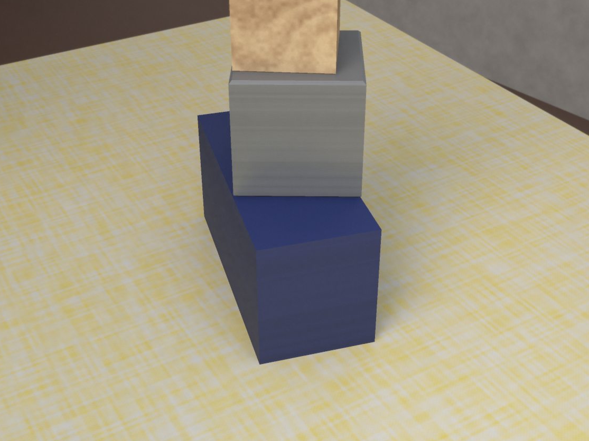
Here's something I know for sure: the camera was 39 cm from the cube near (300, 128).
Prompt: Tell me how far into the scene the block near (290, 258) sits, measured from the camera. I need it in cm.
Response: 38.4

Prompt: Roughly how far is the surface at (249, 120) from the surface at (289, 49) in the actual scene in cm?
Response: 3.5

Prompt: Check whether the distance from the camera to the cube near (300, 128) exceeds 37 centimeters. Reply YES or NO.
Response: YES

